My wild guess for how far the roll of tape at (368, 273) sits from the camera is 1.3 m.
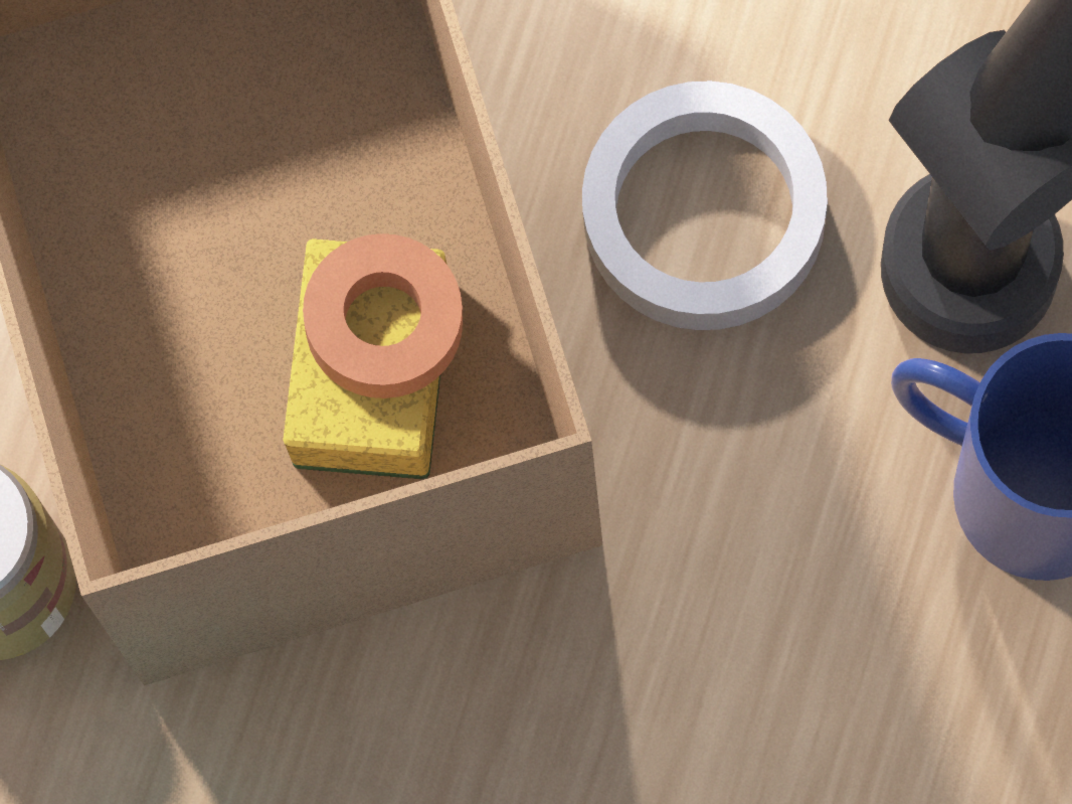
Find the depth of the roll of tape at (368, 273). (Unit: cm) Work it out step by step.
Actual size ≈ 6.5 cm
Endpoints: (304, 323), (461, 308)
Size in pixels = √((461 − 304)² + (323 − 308)²) = 158 px
Focal length ≈ 3930 px
Depth = focal length × actual size / size in pixels = 3930 × 6.5 / 158 = 161.7 cm
